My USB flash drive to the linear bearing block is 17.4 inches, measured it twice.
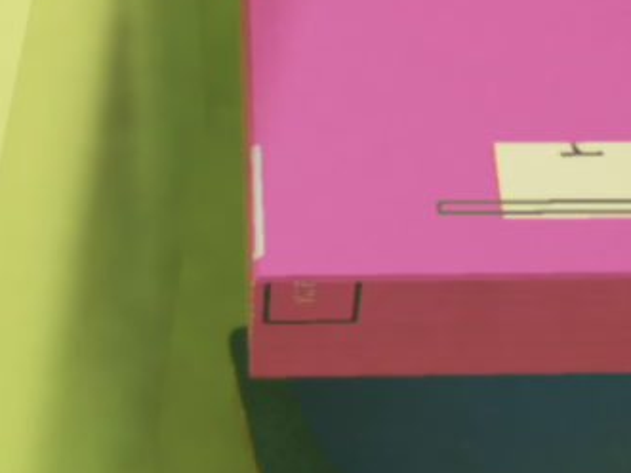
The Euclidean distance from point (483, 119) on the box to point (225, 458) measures 7.2 inches.
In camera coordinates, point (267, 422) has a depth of 17.4 inches.
